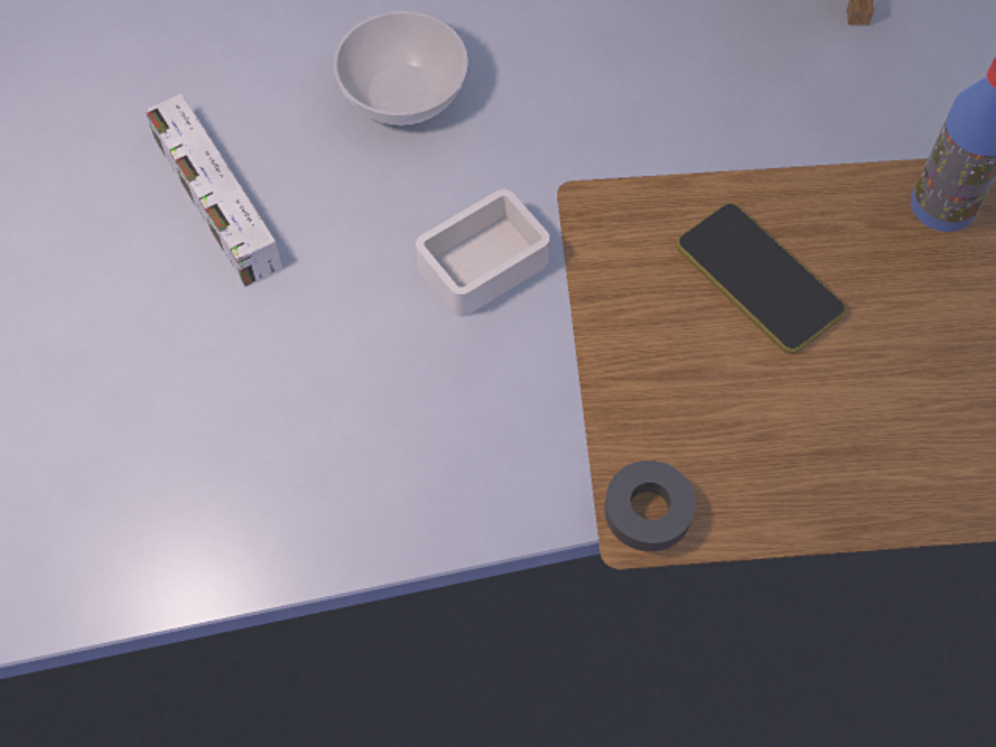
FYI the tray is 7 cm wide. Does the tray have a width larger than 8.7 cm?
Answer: No.
